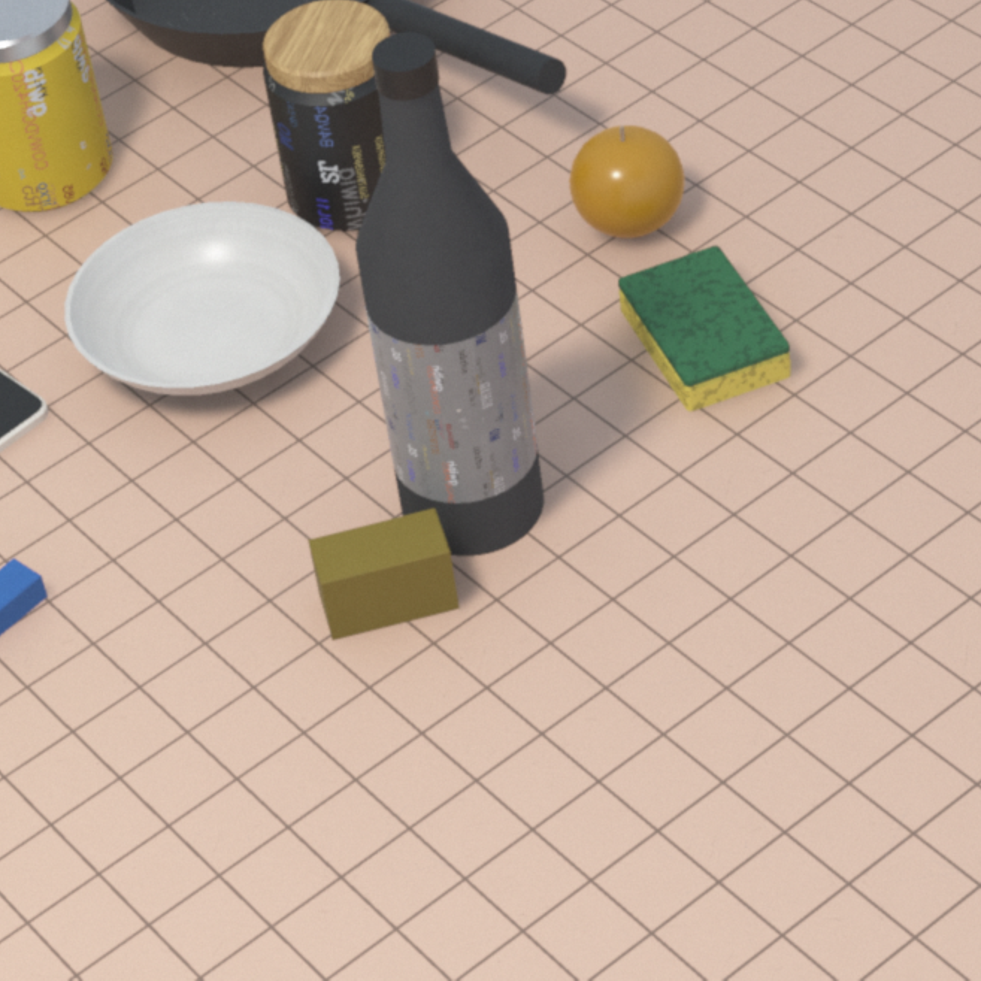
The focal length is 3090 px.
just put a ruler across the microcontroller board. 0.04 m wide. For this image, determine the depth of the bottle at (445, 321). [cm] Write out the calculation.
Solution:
Actual span: about 7.4 cm
Edges: (366, 306), (515, 281)
Apparent span = sqrt((515 - 366)^2 + (306 - 281)^2) = 151 px
Distance = focal length * actual span / apparent span = 3090 * 7.4 / 151 = 151.4 cm
